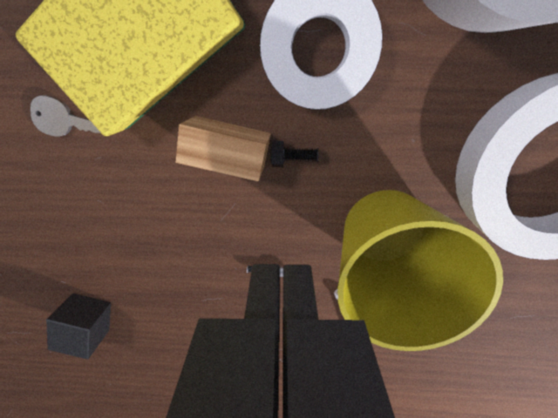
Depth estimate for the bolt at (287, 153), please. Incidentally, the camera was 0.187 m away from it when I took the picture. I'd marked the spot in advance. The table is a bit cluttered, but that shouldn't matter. 0.187 m.
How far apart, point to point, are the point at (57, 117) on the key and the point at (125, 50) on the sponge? 0.072 m.
